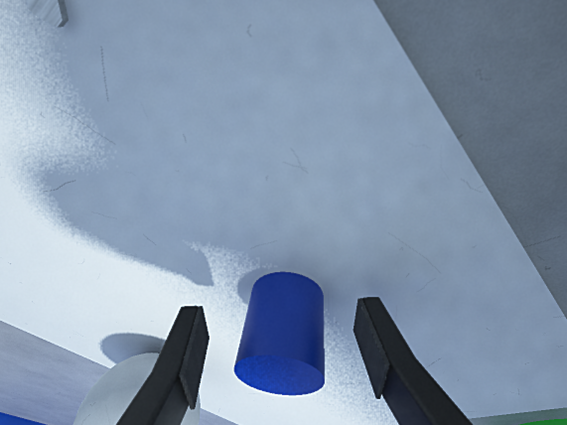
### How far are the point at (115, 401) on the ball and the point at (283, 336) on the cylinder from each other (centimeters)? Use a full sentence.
As the crow flies, the point at (115, 401) on the ball to the point at (283, 336) on the cylinder is 10.8 centimeters.

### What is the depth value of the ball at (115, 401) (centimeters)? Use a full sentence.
The z-distance from the camera to the ball at (115, 401) is 13.4 centimeters.

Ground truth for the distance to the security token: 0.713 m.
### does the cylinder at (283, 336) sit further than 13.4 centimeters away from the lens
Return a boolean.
False

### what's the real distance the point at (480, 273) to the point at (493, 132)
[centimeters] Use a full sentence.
The Euclidean distance from the point at (480, 273) to the point at (493, 132) measures 5.7 centimeters.

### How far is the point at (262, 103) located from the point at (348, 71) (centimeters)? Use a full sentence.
The Euclidean distance from the point at (262, 103) to the point at (348, 71) measures 2.3 centimeters.

